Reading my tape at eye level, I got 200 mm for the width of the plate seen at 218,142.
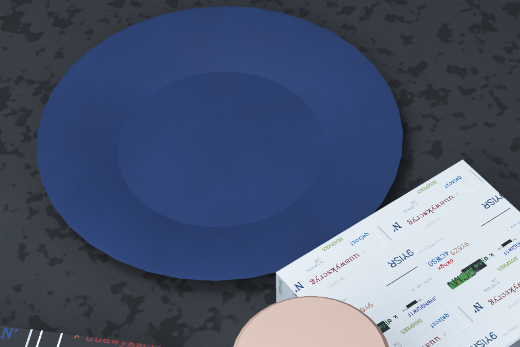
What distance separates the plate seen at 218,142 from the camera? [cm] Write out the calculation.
True span ≈ 20.0 cm, as given
Edge pixels: (36, 156), (402, 130)
Apparent span = sqrt((402 - 36)^2 + (156 - 130)^2) = 367 px
Focal length ≈ 1520 px
Depth = focal length * true span / apparent span = 1520 * 20.0 / 367 = 82.8 cm
